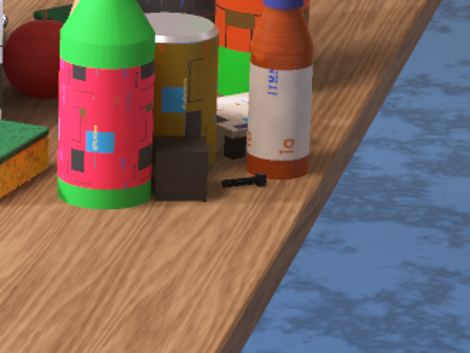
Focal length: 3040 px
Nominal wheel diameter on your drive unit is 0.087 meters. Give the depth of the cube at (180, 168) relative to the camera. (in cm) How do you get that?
Physical span ≈ 3.9 cm
Opposite edges: (153, 168), (207, 168)
Span in the image = 207 - 153 = 54 px
Distance from the camera = focal length * physical span / span in the image = 3040 * 3.9 / 54 = 219.6 cm
